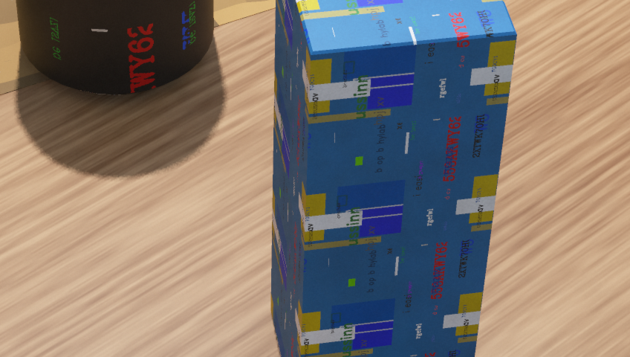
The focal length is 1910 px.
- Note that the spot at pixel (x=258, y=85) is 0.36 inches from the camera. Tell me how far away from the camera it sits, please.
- 0.36 inches can't be right. It looks like about 34.4 inches.
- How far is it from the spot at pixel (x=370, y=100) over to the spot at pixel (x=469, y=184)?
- Roughly 2.2 inches.
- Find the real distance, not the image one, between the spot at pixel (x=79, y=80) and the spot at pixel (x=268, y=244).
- Roughly 4.8 inches.
